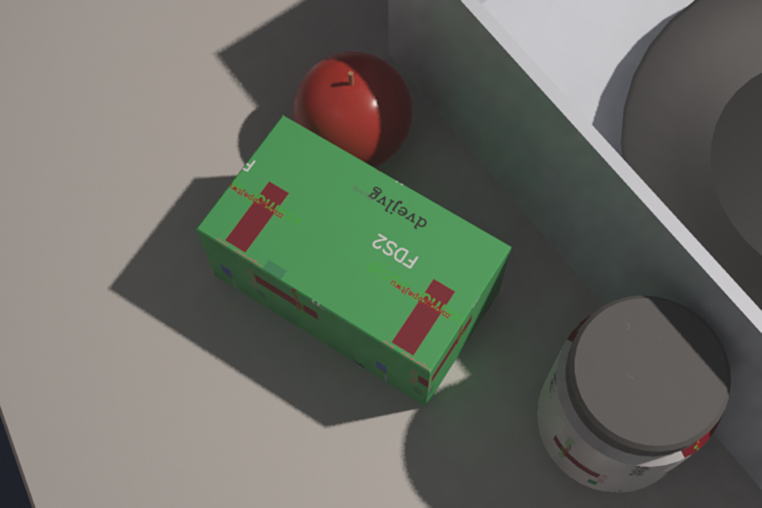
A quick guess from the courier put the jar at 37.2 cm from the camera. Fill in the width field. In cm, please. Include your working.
Depth ≈ 47.4 cm
Edge pixels: (578, 324), (683, 460)
Apparent span = sqrt((683 - 578)^2 + (460 - 324)^2) = 172 px
Focal length ≈ 1090 px
Physical span = depth * apparent span / focal length = 47.4 * 172 / 1090 = 7.5 cm
